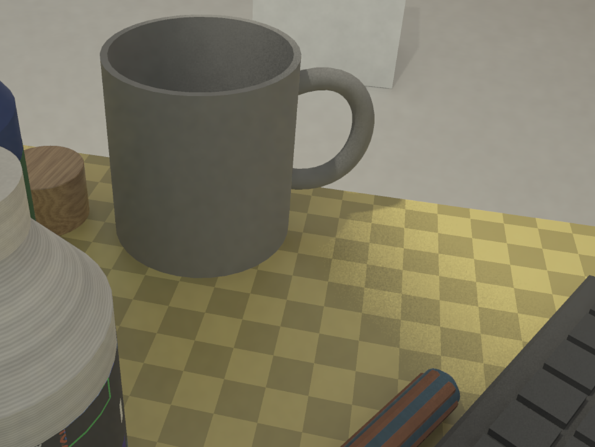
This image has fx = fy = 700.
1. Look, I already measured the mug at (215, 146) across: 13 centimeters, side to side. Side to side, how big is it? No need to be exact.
13 centimeters
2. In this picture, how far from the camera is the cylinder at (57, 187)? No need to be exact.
about 34 centimeters
